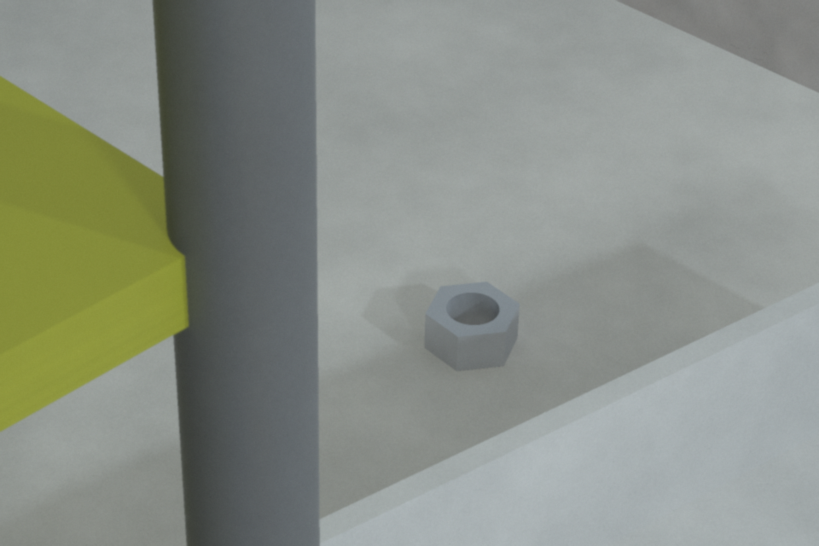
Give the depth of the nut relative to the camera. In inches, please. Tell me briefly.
The distance from the camera to the nut is 23.8 inches.
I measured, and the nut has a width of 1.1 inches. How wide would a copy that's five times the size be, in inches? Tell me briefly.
Going by the figure you gave, it's 5.5 inches.
